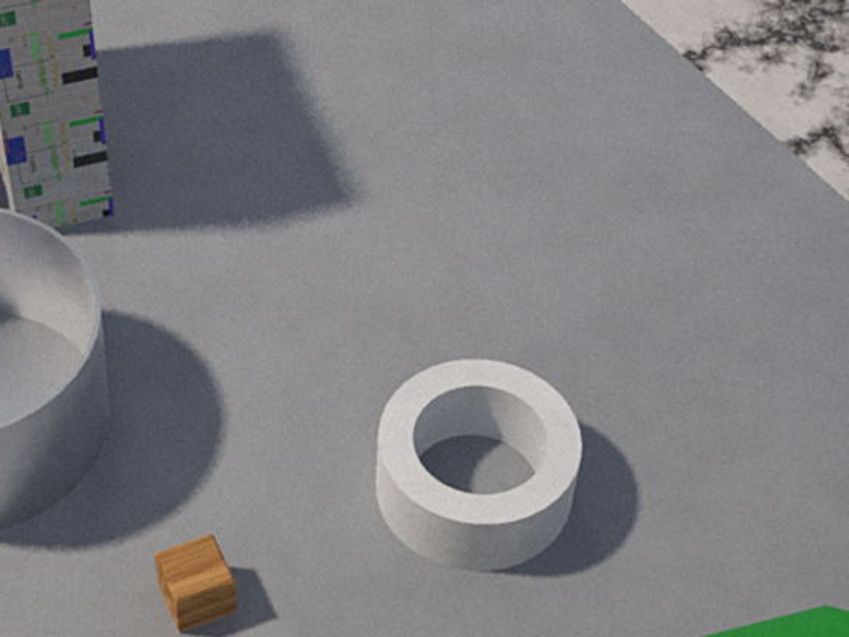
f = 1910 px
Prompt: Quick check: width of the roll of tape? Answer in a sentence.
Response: The roll of tape has a width of 11.1 cm.

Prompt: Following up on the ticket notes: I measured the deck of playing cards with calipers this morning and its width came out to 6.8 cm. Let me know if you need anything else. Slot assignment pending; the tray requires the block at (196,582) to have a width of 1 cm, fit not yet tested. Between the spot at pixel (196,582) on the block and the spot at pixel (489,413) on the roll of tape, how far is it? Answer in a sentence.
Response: The Euclidean distance from the spot at pixel (489,413) on the roll of tape to the spot at pixel (196,582) on the block measures 20.6 cm.

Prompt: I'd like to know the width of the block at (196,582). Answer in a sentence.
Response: The physical width of the block at (196,582) comes out to 3.8 cm.

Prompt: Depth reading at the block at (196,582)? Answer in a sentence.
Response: The camera is separated from the block at (196,582) by 102.9 cm.

